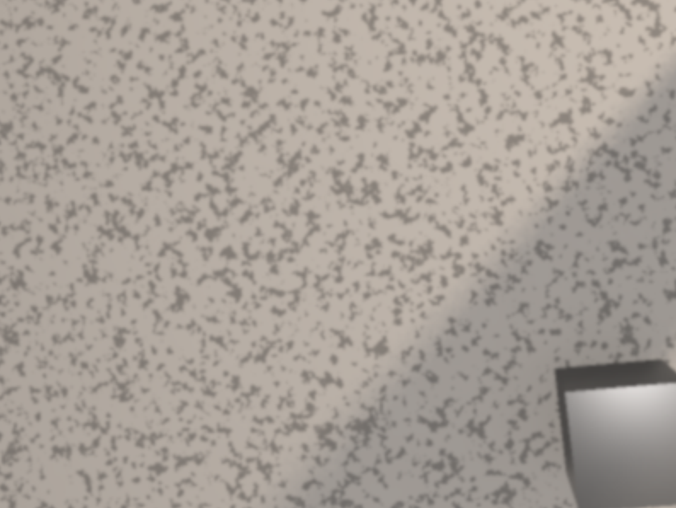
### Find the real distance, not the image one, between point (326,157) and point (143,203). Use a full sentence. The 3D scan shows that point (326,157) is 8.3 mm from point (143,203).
I think there's been a mix-up: it looks like 8.3 cm, not 8.3 mm.

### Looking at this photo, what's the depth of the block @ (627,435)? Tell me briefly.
Depth: 29.5 cm.

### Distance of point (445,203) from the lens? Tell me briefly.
34.3 cm.

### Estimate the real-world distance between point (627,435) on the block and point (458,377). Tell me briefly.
Looks like 7.5 cm.

